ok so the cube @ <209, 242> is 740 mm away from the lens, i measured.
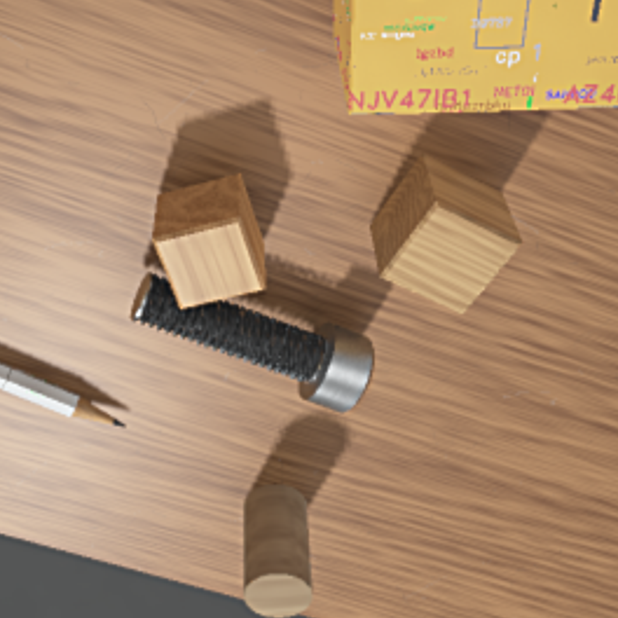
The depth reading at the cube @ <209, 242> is 740 mm.
